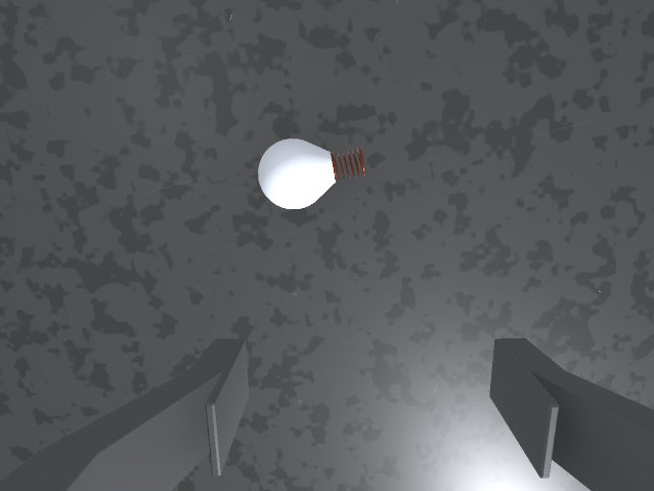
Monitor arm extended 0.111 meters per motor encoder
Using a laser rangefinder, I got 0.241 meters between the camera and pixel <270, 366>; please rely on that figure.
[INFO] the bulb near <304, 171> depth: 0.184 meters
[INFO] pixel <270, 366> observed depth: 0.241 meters
